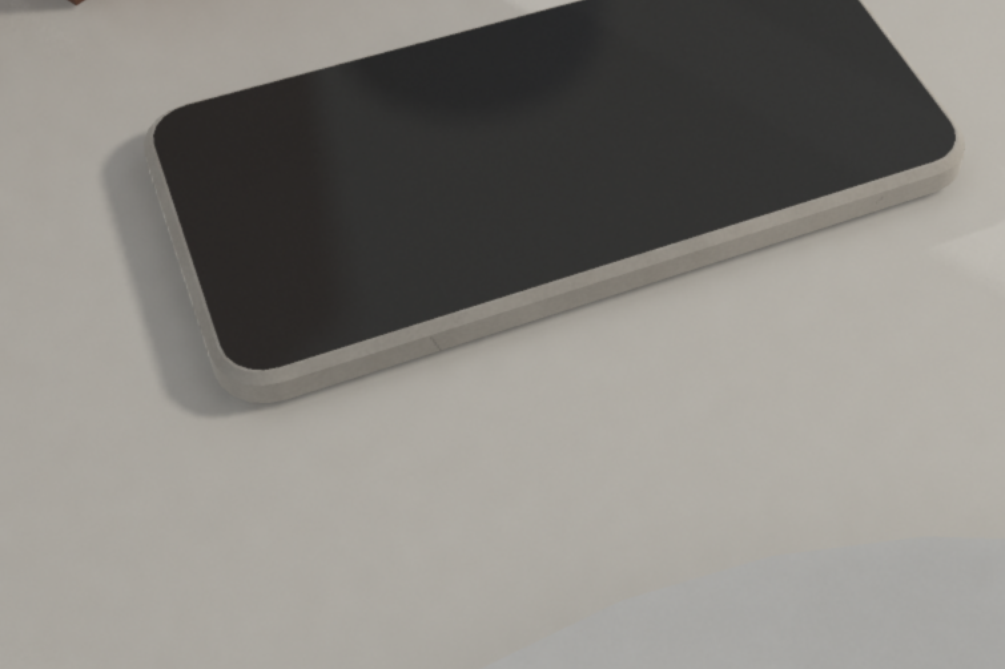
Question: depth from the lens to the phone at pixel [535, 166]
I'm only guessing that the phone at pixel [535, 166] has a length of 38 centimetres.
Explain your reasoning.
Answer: Real size ≈ 14.4 cm
Edges: (181, 269), (894, 41)
Size in pixels = sqrt((894 - 181)^2 + (269 - 41)^2) = 749 px
Focal length ≈ 1820 px
Depth = focal length * real size / size in pixels = 1820 * 14.4 / 749 = 35.0 cm
